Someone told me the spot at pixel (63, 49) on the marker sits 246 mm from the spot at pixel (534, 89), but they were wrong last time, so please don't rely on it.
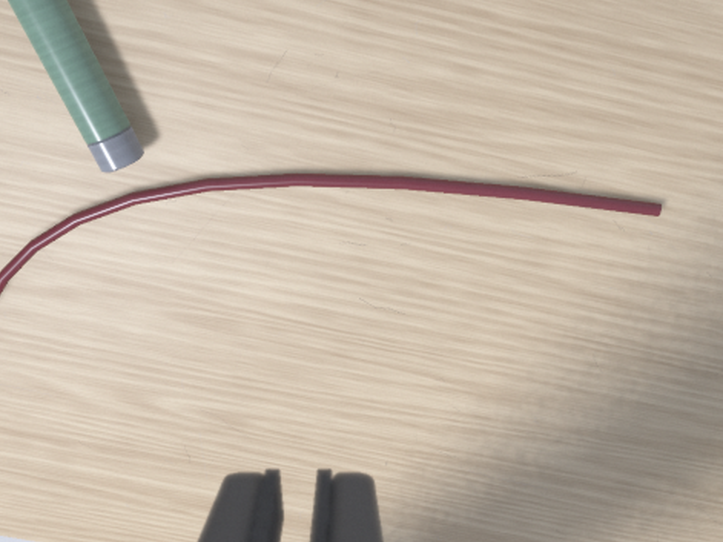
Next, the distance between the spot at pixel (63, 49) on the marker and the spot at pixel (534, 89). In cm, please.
about 17.8 centimeters
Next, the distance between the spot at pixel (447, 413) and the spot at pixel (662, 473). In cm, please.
about 11.9 centimeters
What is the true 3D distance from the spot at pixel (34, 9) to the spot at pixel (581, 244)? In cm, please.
about 23.3 centimeters
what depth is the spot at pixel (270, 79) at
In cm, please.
about 30 centimeters
